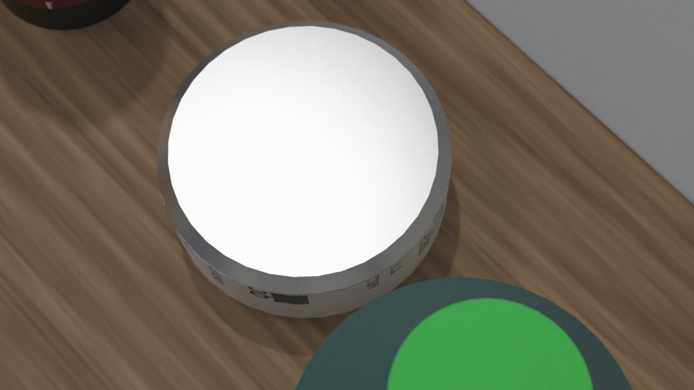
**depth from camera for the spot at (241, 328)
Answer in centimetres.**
37.1 centimetres

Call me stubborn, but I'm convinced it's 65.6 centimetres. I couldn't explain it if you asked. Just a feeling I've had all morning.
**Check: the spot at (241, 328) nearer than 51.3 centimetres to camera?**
yes

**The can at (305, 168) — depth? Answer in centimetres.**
35.1 centimetres

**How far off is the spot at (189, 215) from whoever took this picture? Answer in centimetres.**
34.7 centimetres

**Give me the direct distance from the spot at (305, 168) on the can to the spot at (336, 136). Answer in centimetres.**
1.3 centimetres

